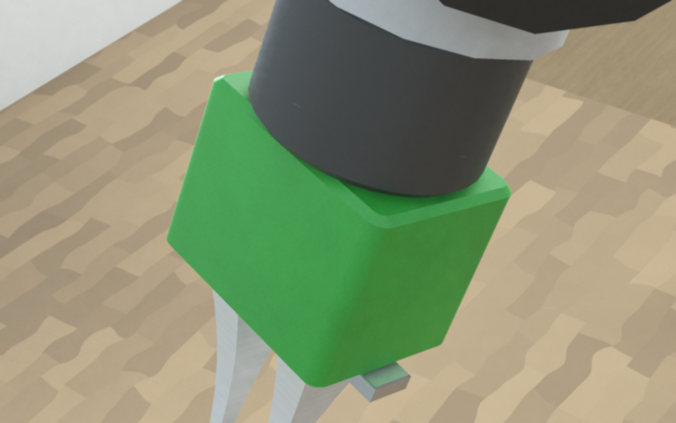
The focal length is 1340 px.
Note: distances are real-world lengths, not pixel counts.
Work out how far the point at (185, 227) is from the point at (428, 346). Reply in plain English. The direct distance between the point at (185, 227) and the point at (428, 346) works out to 8.1 centimetres.
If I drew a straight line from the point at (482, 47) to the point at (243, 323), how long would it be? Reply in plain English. The segment joining the point at (482, 47) and the point at (243, 323) has a length of 13.7 centimetres.
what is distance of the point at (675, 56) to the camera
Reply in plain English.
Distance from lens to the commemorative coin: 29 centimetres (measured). In camera coordinates, the point at (675, 56) has a depth of 290.3 centimetres.
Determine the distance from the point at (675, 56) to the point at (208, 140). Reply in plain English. Going straight from the point at (675, 56) to the point at (208, 140) covers 265.1 centimetres.
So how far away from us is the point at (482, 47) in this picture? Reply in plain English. The point at (482, 47) is at a depth of 32.5 centimetres.
